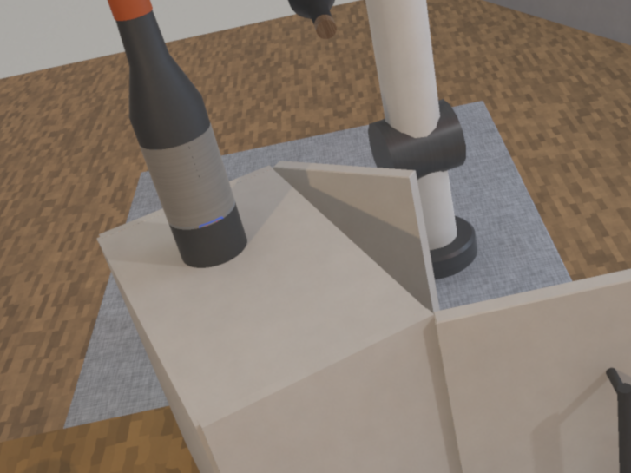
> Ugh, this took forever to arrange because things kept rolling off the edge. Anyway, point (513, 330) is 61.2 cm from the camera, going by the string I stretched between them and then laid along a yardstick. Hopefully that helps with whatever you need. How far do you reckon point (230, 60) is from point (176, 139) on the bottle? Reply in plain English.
Straight line: 416.2 cm.
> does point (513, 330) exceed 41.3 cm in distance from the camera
Yes
